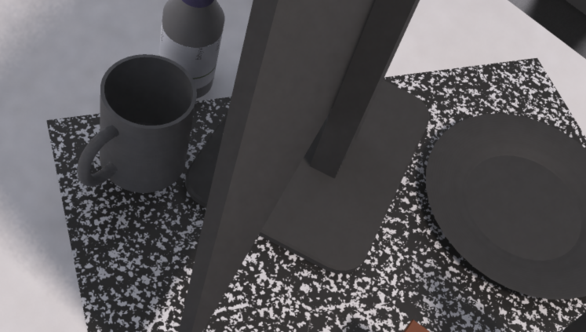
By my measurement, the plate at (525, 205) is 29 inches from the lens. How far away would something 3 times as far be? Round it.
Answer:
87 inches
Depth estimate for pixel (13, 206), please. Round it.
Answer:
25 inches
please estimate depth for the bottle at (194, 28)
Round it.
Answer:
26 inches
